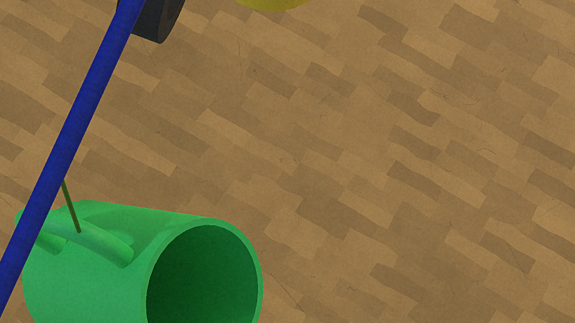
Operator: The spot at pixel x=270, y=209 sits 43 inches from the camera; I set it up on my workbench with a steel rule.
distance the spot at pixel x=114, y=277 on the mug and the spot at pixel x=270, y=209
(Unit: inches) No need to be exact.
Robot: 15
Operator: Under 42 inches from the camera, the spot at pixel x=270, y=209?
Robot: no
